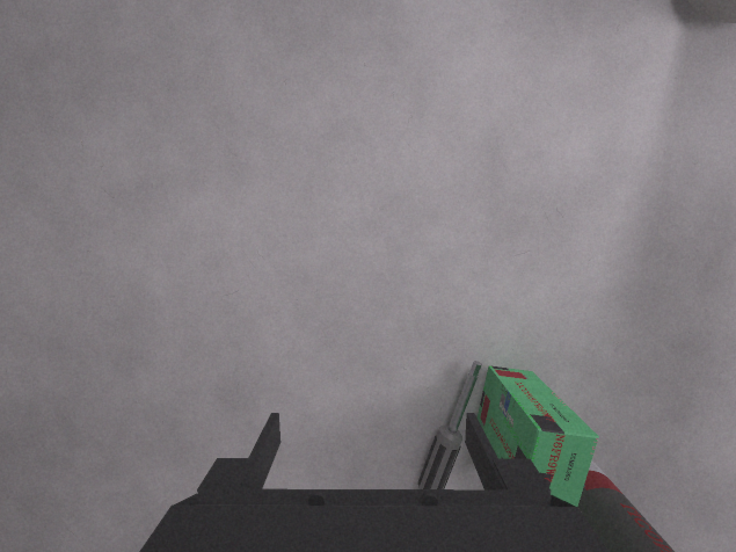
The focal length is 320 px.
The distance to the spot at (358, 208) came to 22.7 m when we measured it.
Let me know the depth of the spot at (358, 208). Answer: It looks closer to 22.7 centimeters, so I'd double-check that 22.7 m.
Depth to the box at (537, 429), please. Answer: Approx. 17.5 centimeters
